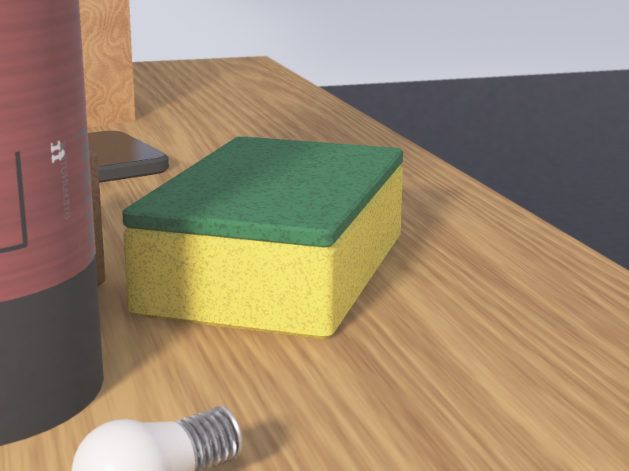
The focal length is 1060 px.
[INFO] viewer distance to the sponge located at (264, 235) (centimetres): 33.4
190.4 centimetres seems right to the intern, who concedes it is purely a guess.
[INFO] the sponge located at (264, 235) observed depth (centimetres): 33.4
